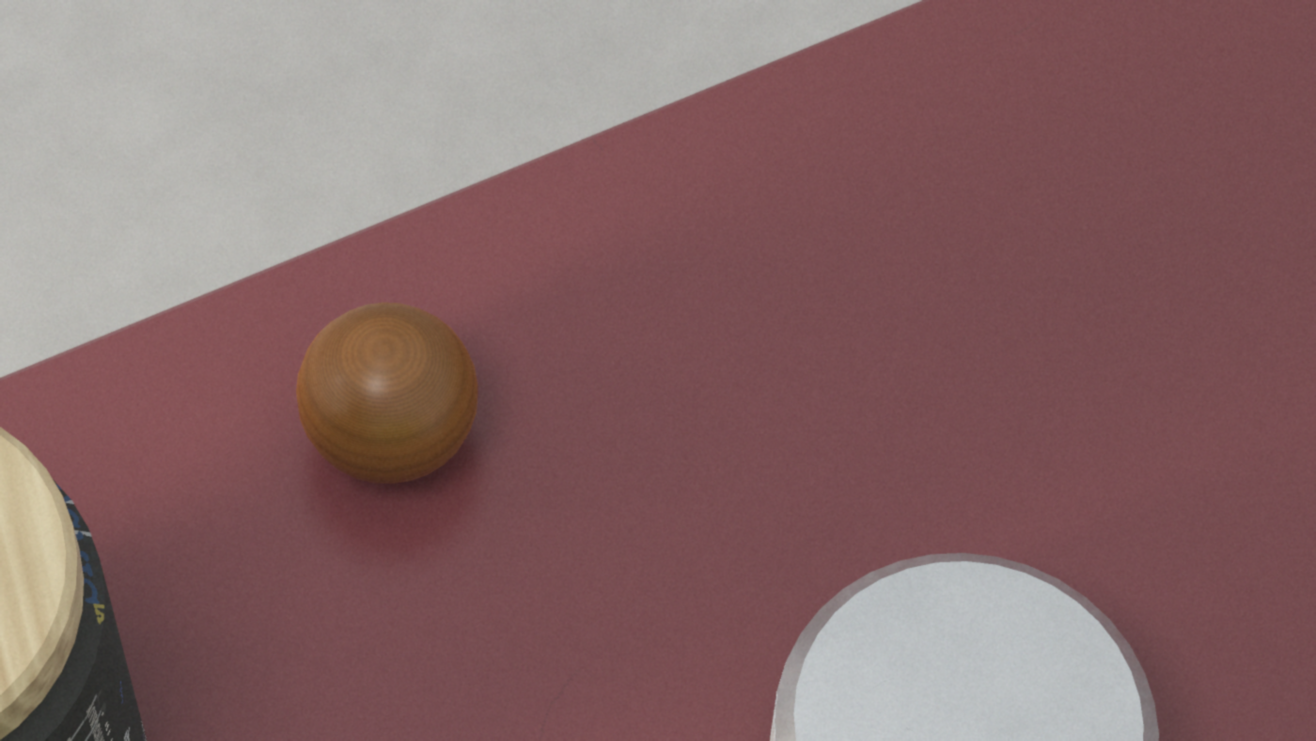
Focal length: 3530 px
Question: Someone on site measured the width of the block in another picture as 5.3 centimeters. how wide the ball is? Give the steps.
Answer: Distance from the camera ≈ 81.5 cm
Edge pixels: (298, 405), (477, 380)
Size in the image = √((477 − 298)² + (405 − 380)²) = 181 px
Actual size = distance from the camera × size in the image / focal length = 81.5 × 181 / 3530 = 4.2 cm
